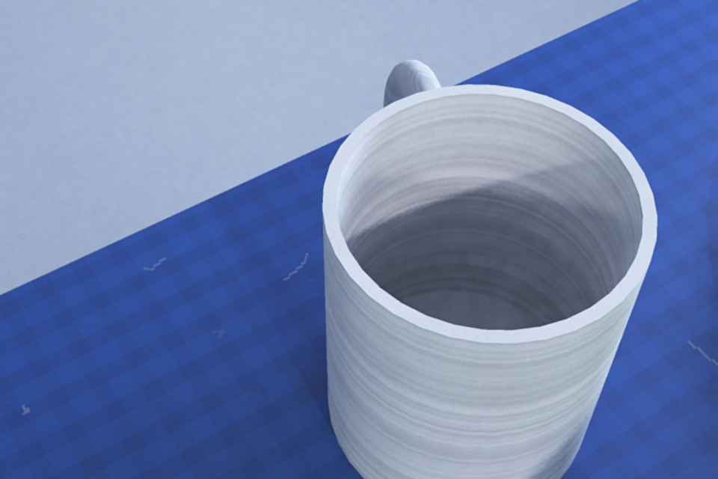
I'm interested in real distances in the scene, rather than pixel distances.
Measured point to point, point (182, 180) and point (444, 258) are 1098 mm apart.
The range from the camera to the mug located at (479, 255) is 302 mm.
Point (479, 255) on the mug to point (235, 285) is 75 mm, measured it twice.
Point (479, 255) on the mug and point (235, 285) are 75 mm apart.
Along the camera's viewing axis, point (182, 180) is 1364 mm out.
